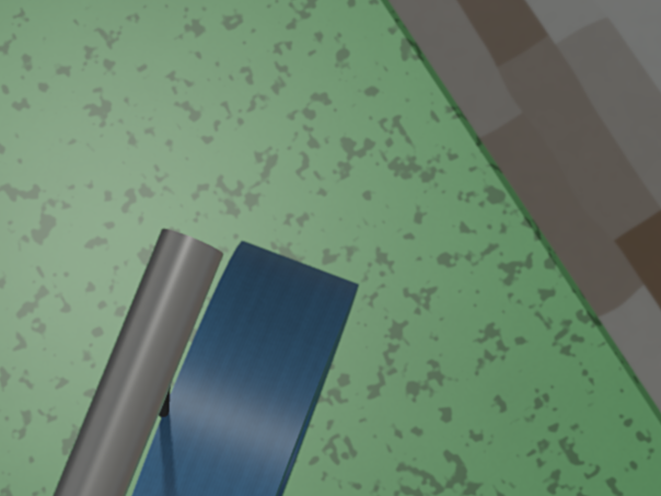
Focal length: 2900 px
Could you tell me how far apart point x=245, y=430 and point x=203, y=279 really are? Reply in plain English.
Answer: approx 7.1 cm
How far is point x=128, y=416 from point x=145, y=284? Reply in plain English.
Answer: About 1.6 cm, straight-line.
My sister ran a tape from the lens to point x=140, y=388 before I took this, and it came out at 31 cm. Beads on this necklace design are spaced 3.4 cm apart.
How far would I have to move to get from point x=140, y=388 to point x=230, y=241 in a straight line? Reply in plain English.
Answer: Straight line: 26.2 cm.
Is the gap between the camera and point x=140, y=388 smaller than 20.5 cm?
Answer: No.
